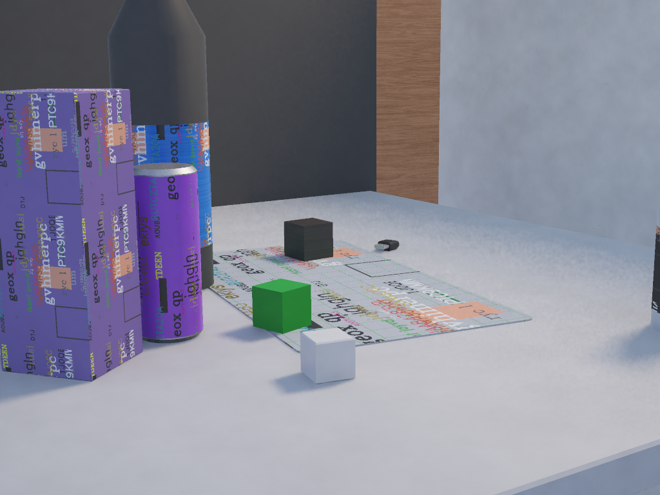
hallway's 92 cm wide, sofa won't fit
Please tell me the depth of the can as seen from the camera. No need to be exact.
71 cm.
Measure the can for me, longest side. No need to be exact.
14 cm.
